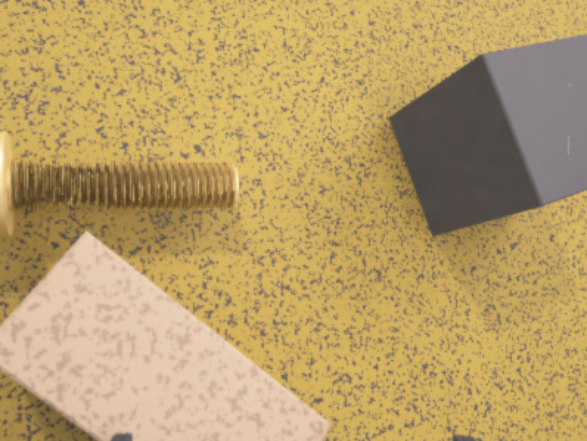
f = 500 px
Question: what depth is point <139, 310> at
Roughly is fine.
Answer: about 12 cm

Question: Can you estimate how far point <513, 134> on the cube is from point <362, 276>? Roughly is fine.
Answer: about 7 cm

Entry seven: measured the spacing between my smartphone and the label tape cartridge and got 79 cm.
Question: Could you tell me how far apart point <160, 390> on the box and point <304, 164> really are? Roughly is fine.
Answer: about 11 cm

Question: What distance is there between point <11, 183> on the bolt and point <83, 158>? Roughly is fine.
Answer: about 3 cm

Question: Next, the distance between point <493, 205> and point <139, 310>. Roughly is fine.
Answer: about 13 cm

